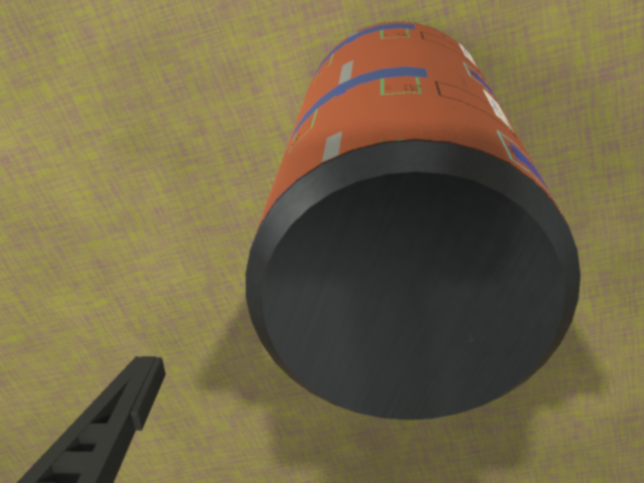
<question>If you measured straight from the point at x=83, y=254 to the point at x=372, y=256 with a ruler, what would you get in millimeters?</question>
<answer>188 mm</answer>
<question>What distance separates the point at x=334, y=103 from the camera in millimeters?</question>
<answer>141 mm</answer>
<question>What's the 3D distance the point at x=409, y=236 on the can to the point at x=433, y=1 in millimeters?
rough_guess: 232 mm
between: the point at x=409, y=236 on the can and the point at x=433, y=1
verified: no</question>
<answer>125 mm</answer>
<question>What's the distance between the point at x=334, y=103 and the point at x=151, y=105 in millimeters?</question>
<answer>112 mm</answer>
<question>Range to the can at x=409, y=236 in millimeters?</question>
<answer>110 mm</answer>
